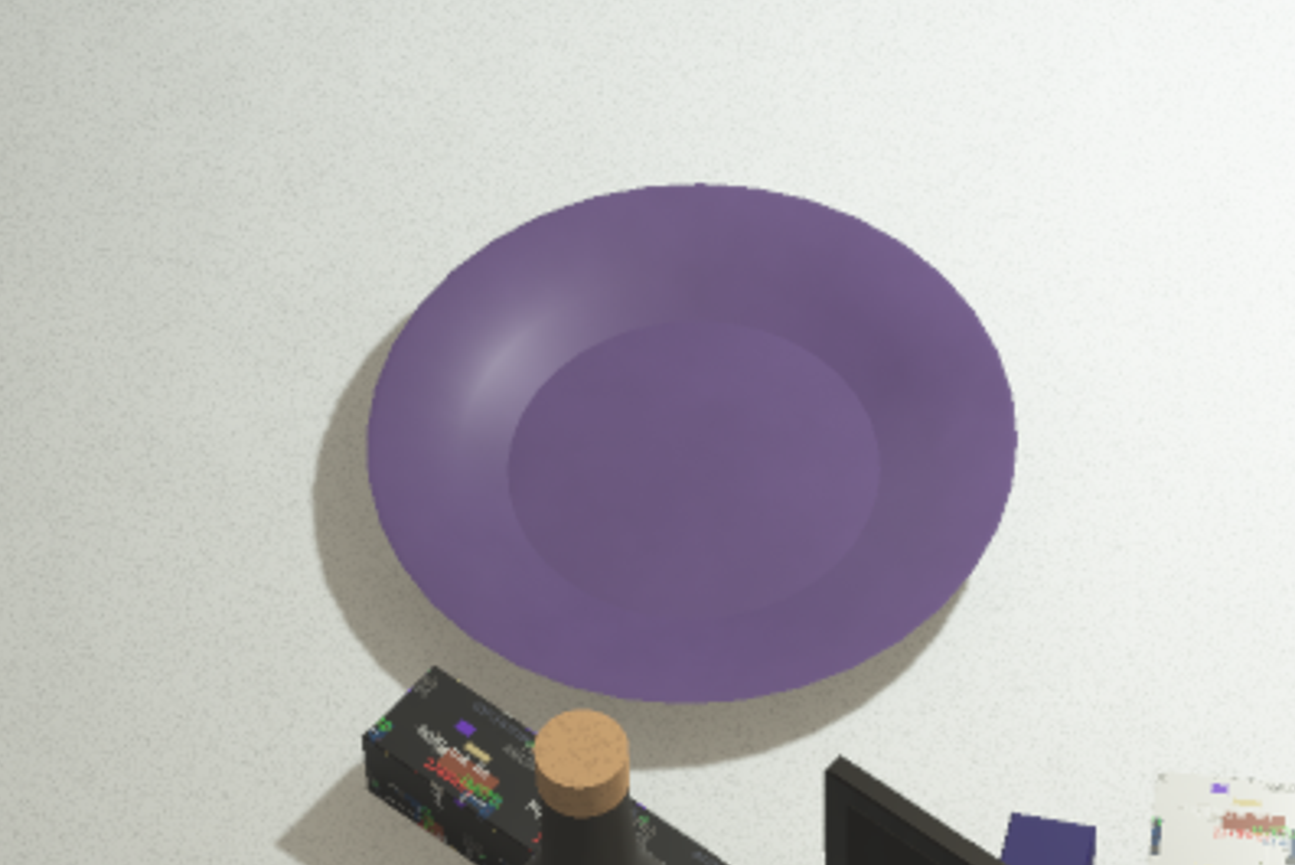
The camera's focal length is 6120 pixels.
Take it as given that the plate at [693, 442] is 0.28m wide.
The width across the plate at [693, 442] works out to 0.28m.
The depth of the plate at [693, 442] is 2.7m.
